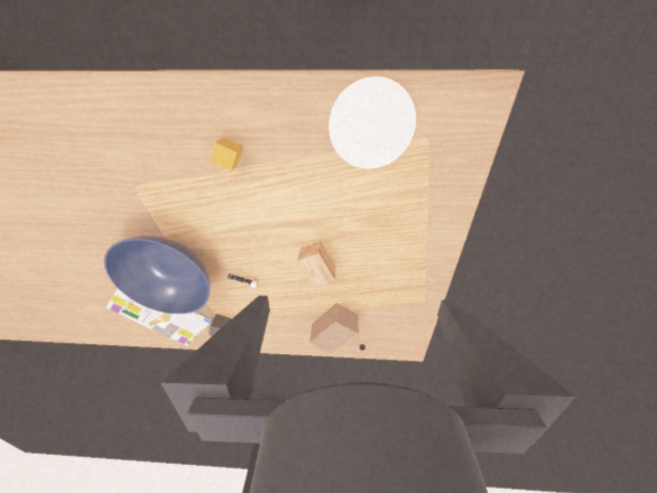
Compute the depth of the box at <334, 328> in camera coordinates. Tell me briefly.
Roughly 48.3 cm from the viewpoint.

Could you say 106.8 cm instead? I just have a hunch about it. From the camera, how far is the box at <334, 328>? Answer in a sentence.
Its depth is about 48.3 cm.

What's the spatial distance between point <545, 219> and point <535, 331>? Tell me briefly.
Close to 89 cm.

